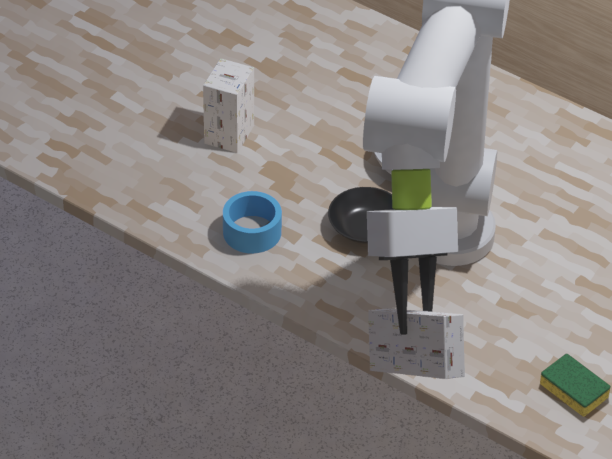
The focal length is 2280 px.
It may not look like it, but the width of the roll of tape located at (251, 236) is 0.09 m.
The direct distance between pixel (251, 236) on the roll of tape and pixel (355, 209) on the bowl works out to 0.19 m.
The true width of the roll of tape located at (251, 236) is 0.09 m.
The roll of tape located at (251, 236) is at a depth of 3.52 m.
